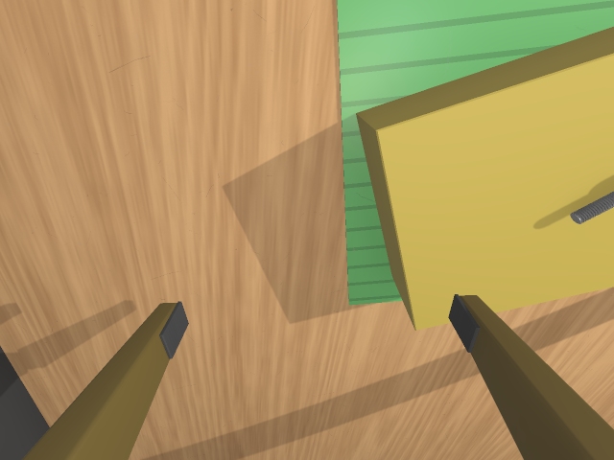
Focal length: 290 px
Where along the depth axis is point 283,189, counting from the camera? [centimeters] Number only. 24.5
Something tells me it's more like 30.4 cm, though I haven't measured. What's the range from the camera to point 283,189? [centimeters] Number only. 24.5
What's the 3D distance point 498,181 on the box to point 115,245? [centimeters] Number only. 31.1
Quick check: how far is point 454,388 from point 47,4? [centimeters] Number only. 54.3
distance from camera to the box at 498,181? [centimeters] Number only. 16.8
